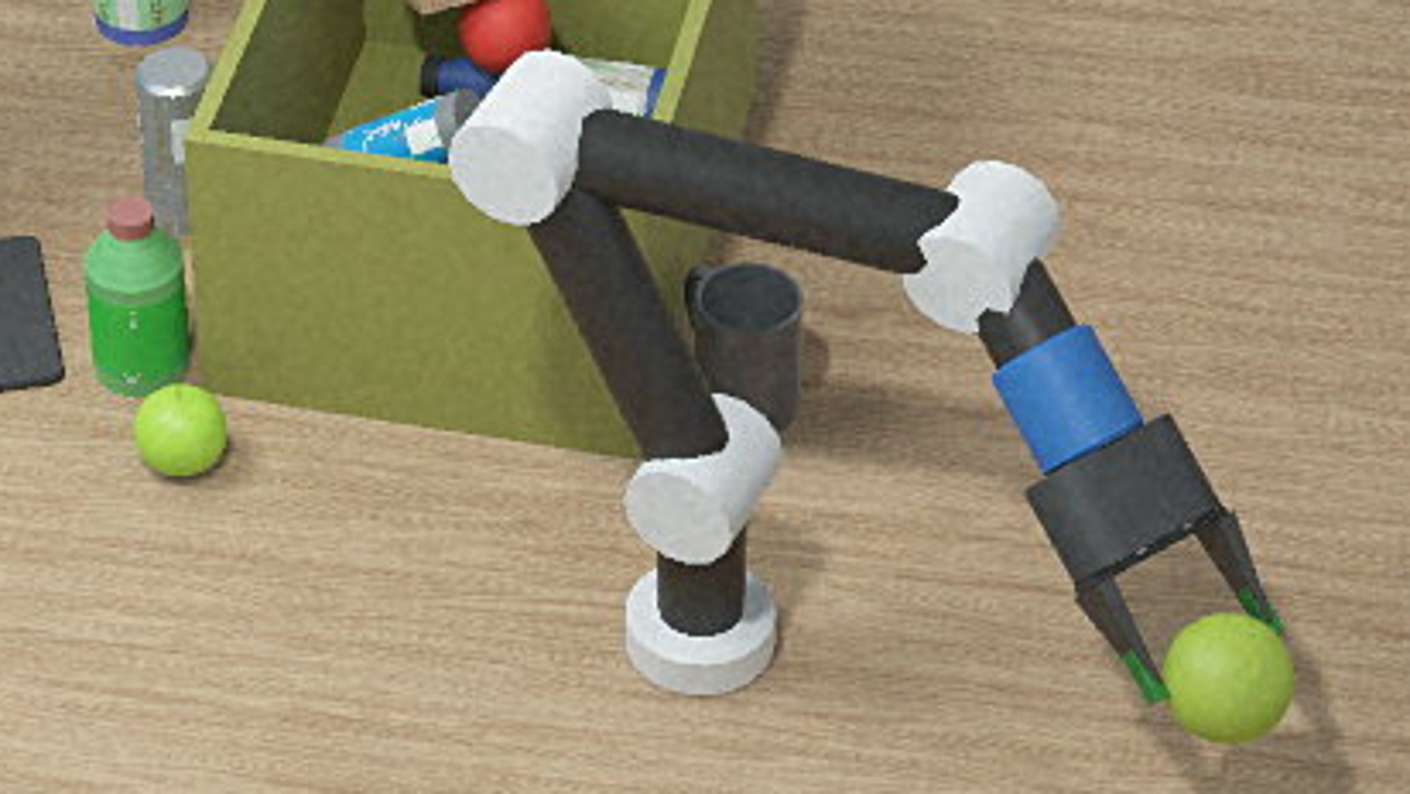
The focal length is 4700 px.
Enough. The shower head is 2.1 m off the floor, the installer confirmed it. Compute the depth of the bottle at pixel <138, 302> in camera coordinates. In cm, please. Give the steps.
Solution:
True size ≈ 6.3 cm
Endpoints: (87, 301), (182, 294)
Apparent size = √((182 − 87)² + (301 − 294)²) = 95 px
Depth = focal length × true size / apparent size = 4700 × 6.3 / 95 = 311.7 cm
